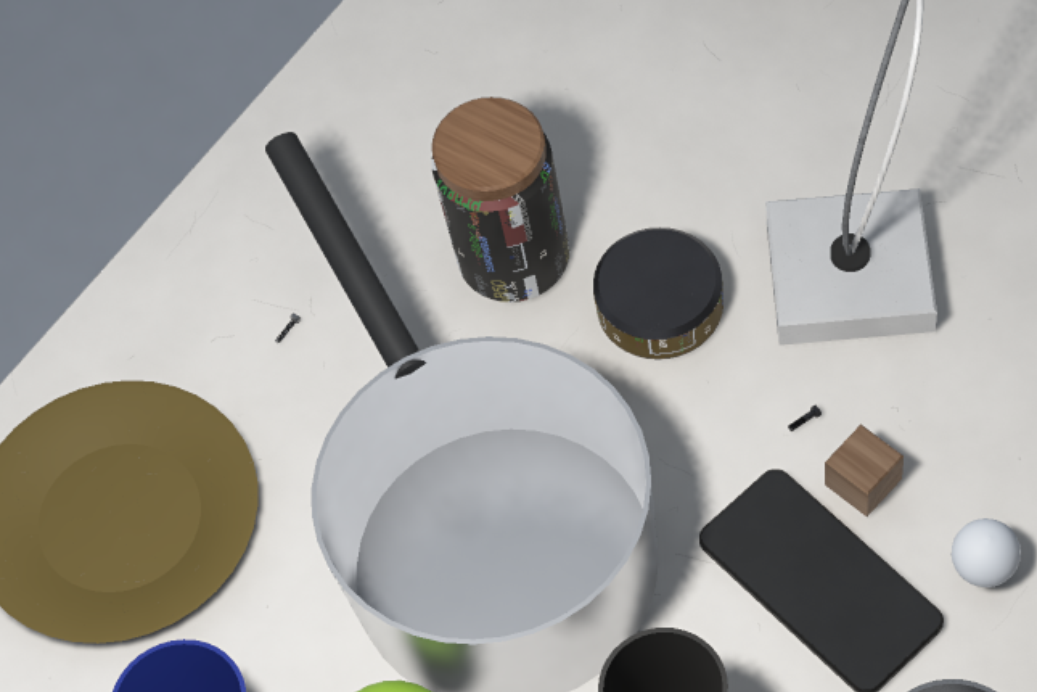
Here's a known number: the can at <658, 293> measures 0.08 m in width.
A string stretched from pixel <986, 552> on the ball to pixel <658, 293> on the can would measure 0.27 m.
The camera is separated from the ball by 1.28 m.
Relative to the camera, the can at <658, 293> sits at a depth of 1.36 m.
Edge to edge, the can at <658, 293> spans 0.08 m.
